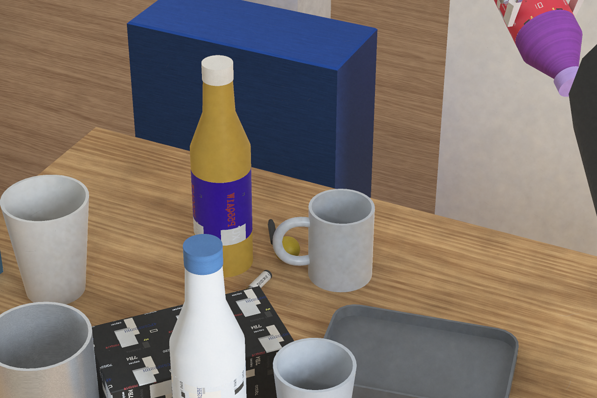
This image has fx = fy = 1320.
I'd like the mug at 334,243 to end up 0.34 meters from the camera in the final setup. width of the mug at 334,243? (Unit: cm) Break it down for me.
Distance from the camera: about 131.0 cm
Edge pixels: (273, 237), (373, 241)
Span in pixels = sqrt((373 - 273)^2 + (241 - 237)^2) = 100 px
Actual span = distance from the camera * span in pixels / focal length = 131.0 * 100 / 1320 = 9.9 cm
